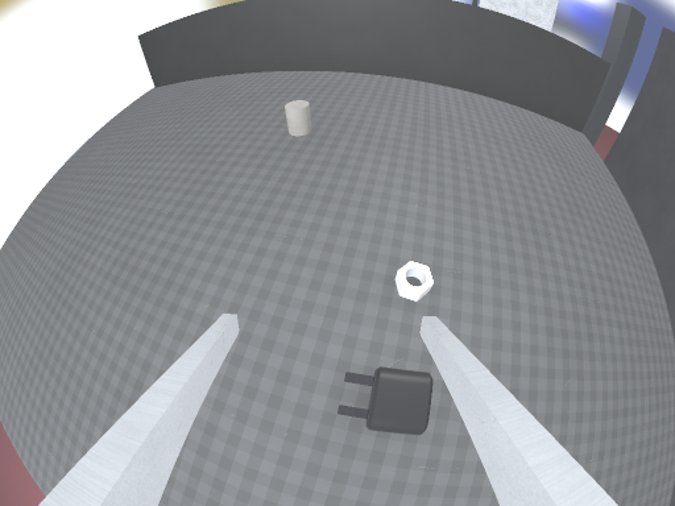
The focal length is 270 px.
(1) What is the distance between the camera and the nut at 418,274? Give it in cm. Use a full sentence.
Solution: The range from the camera to the nut at 418,274 is 21 cm.
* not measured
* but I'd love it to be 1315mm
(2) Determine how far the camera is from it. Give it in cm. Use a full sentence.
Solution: The nut at 418,274 sits 21 cm from the camera.
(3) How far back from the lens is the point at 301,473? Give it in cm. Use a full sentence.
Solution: The range from the camera to the point at 301,473 is 13.4 cm.
